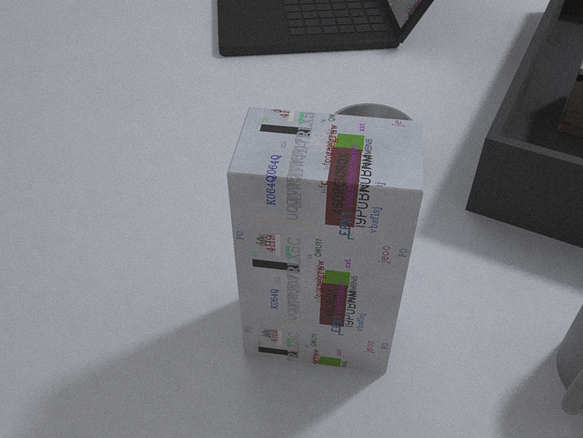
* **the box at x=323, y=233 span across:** 95 millimeters
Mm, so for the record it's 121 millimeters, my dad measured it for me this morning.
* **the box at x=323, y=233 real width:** 121 millimeters
